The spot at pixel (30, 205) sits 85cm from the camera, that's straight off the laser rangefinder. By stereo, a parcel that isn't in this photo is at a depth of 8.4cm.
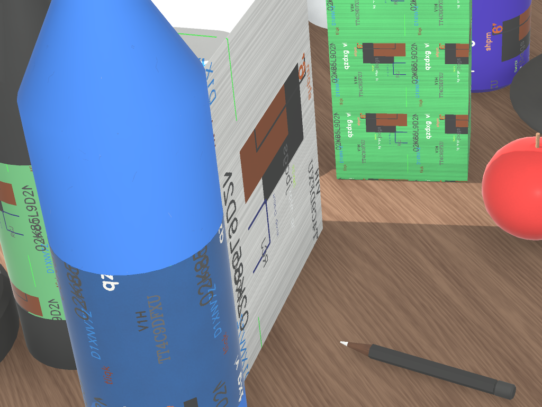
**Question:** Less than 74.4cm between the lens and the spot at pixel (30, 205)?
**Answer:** no

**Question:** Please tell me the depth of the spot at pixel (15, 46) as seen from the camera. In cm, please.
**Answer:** 79.9cm

